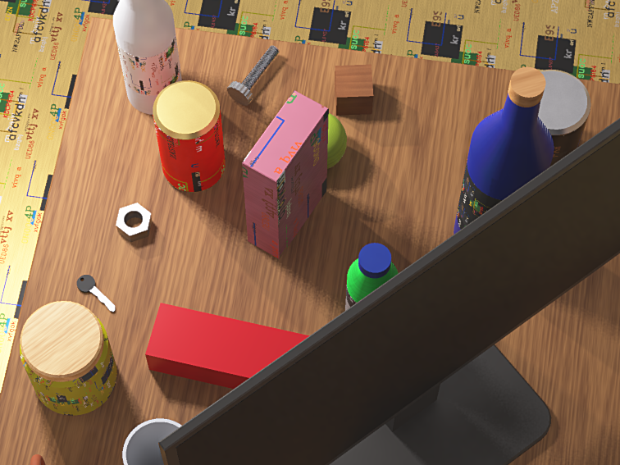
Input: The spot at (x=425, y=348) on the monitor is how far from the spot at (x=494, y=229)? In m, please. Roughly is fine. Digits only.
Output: 0.2
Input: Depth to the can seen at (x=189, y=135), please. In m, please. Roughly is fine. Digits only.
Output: 1.6
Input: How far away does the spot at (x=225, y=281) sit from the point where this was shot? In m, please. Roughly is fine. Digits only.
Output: 1.6
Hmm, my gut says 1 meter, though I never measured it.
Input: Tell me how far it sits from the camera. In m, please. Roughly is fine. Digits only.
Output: 1.6
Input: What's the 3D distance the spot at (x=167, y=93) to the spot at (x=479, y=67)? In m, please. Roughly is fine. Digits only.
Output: 0.4
